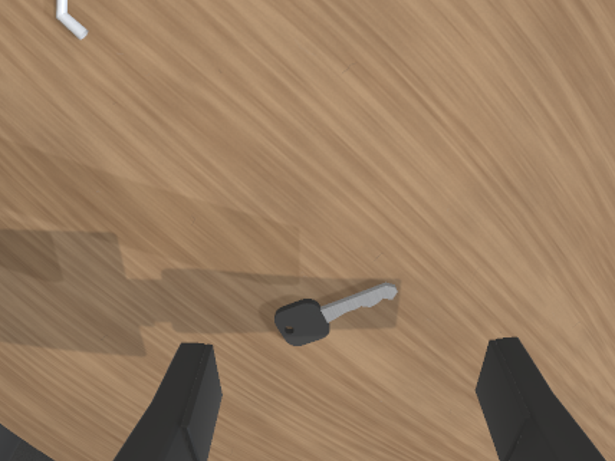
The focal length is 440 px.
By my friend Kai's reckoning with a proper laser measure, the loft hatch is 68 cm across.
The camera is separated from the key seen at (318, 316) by 17 cm.
